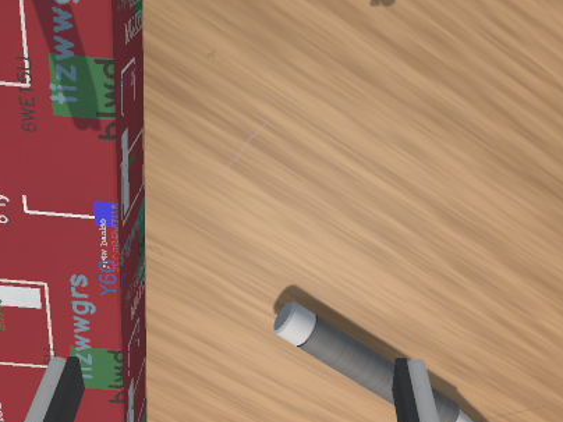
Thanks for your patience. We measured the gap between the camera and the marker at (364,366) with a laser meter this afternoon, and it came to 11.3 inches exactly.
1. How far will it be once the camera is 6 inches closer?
That comes to 5.3 inches.
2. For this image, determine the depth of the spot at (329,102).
The camera is 10 inches from the spot at (329,102).
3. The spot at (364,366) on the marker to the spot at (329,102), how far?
I get 4.3 inches.
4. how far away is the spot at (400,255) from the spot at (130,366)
It comes to 4.5 inches.
